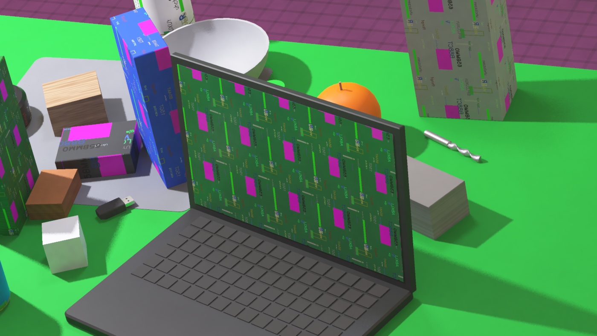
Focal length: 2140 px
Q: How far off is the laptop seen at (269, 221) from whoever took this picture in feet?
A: ~7.4 ft
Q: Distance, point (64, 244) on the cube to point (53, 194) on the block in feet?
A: ~0.4 ft
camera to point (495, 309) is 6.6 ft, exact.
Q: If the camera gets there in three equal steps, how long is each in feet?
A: 2.2 ft
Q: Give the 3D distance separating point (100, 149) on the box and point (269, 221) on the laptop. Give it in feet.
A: ~0.8 ft
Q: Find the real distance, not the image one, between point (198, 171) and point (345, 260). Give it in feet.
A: ~0.6 ft
